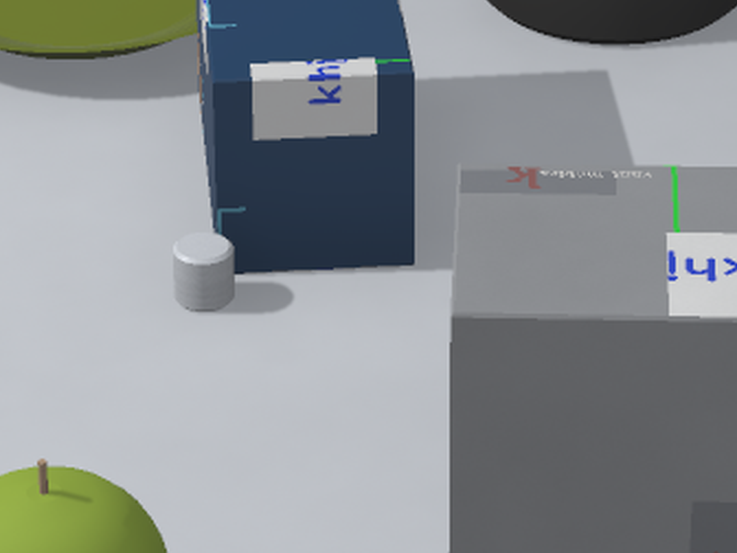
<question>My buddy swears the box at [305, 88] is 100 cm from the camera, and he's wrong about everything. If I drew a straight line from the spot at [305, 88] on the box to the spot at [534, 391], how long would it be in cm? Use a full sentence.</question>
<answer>A string stretched from the spot at [305, 88] on the box to the spot at [534, 391] would measure 41 cm.</answer>
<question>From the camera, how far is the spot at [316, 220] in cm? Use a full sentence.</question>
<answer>The distance between the lens and the spot at [316, 220] is 136 cm.</answer>
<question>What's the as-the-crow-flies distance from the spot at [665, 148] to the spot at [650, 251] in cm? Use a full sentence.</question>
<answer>The Euclidean distance from the spot at [665, 148] to the spot at [650, 251] measures 49 cm.</answer>
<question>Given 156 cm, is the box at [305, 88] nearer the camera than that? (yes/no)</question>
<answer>yes</answer>
